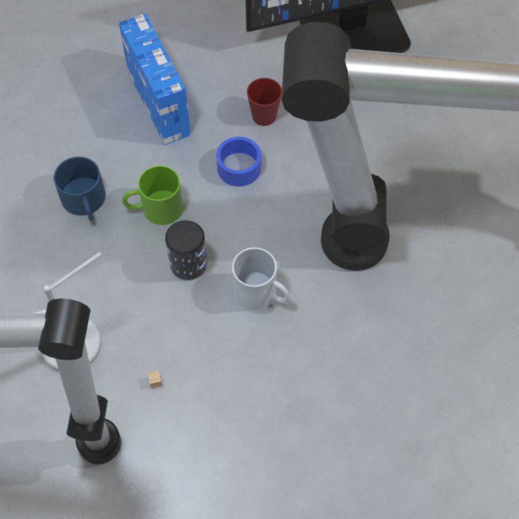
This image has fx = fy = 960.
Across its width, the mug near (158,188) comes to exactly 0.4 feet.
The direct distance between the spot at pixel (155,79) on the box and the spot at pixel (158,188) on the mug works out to 0.8 feet.
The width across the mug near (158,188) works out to 0.4 feet.
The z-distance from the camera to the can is 6.4 feet.
